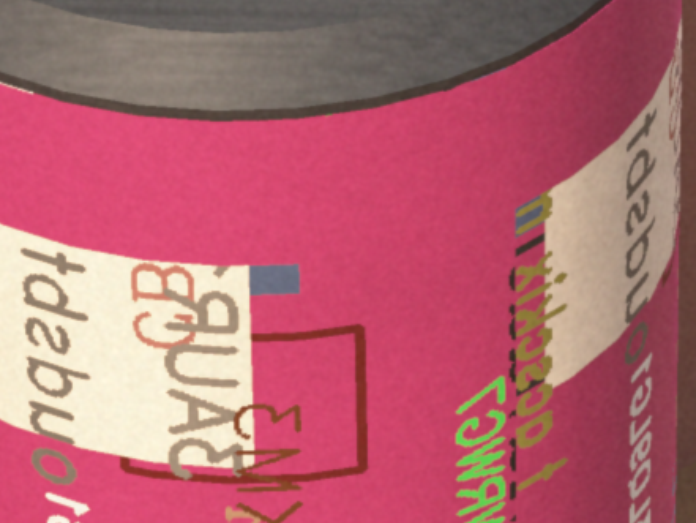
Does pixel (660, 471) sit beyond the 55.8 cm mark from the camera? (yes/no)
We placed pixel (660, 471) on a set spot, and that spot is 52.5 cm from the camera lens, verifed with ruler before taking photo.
no
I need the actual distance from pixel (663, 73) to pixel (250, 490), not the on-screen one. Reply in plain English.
3.9 cm
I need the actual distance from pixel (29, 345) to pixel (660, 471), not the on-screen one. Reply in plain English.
5.2 cm
